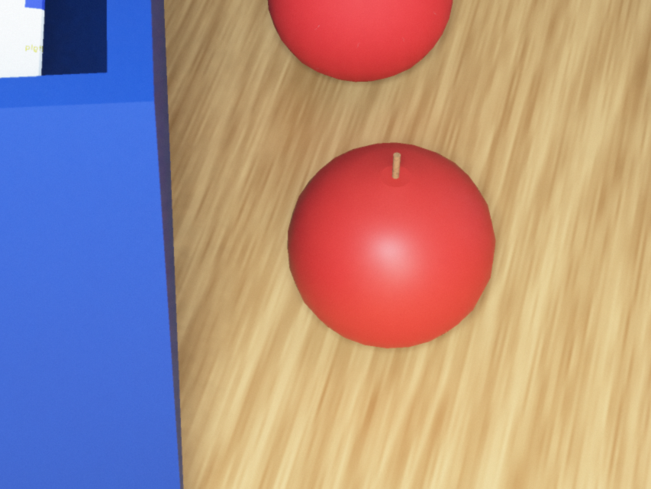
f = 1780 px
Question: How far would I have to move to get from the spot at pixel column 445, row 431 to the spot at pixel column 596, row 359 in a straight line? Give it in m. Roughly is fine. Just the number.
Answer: 0.07

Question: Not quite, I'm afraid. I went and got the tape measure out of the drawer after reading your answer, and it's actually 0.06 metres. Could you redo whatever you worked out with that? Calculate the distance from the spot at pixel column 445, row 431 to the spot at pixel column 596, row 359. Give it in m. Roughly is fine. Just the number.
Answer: 0.06

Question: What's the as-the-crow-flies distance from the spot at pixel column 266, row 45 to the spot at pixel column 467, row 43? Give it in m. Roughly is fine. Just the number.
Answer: 0.08

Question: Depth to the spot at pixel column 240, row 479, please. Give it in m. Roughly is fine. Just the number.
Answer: 0.55

